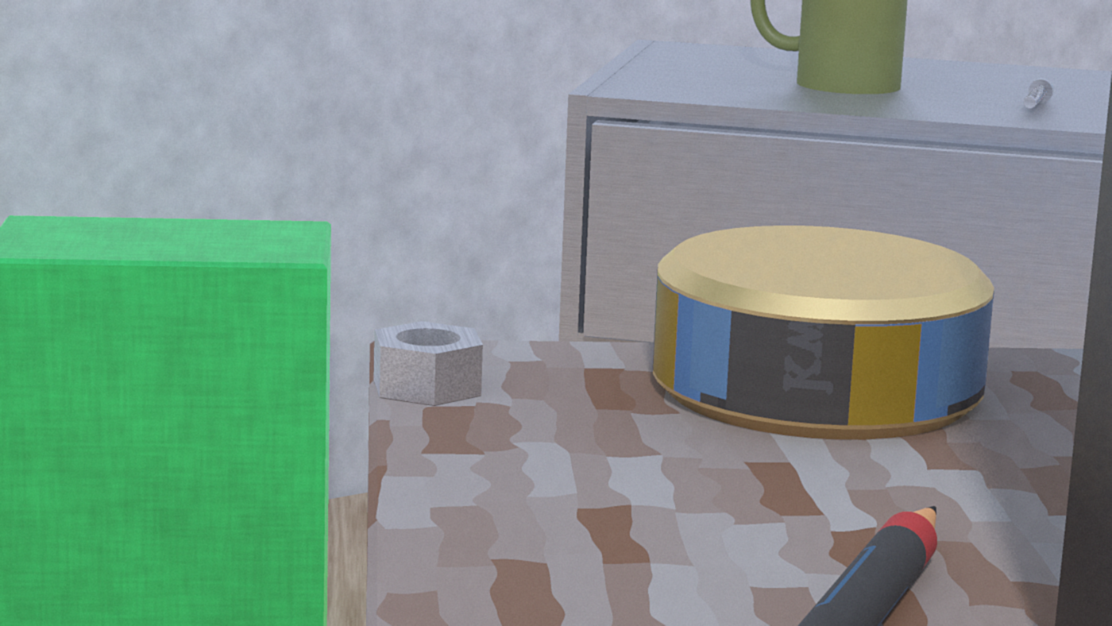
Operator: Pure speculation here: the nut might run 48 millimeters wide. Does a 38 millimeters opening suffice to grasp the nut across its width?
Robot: Yes.
